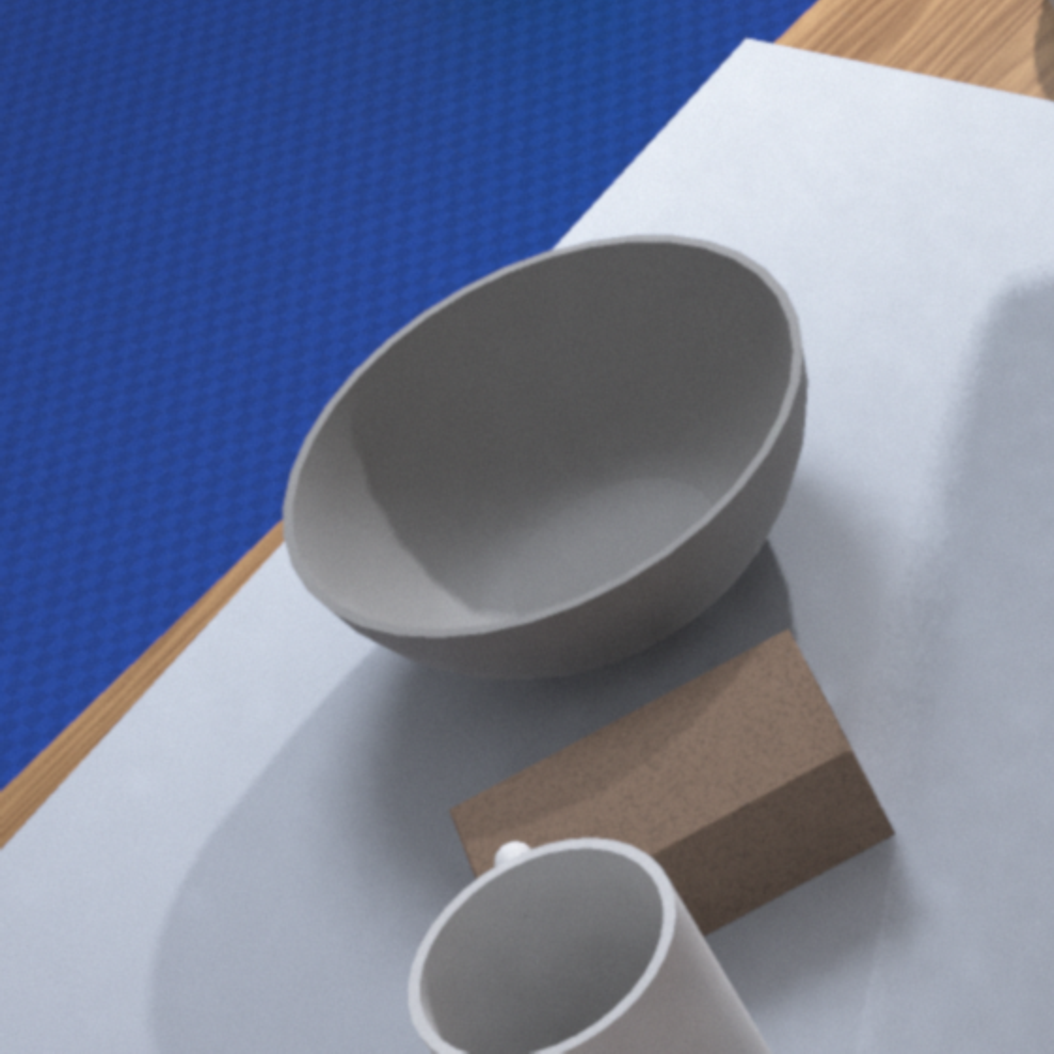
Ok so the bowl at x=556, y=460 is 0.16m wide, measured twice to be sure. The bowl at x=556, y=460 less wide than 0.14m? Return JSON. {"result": false}
